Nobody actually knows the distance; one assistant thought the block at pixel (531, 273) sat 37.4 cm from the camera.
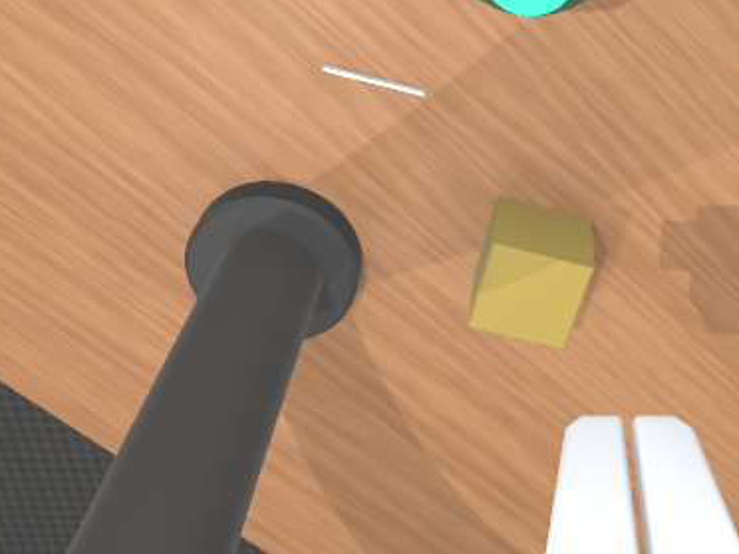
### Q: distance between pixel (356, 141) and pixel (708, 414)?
25.8 cm

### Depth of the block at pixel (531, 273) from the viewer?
49.9 cm

